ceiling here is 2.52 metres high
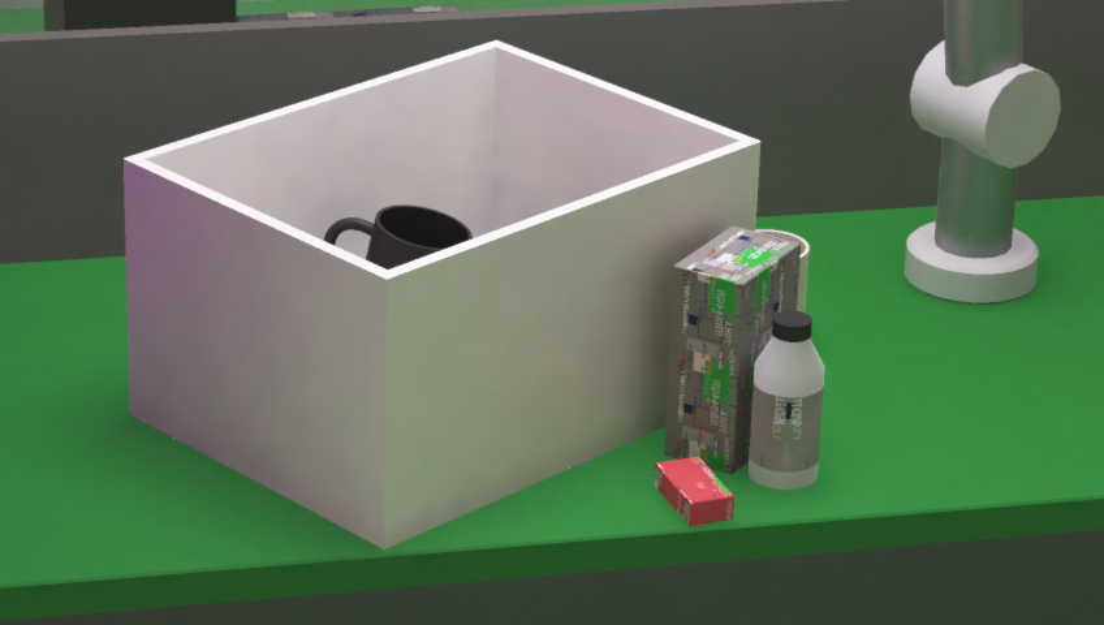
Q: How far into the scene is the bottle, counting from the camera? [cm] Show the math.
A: True size ≈ 14.0 cm
Edge pixels: (782, 489), (792, 311)
Size in the image = √((792 - 782)² + (489 - 311)²) = 178 px
Focal length ≈ 3460 px
Depth = focal length × true size / size in the image = 3460 × 14.0 / 178 = 272.1 cm
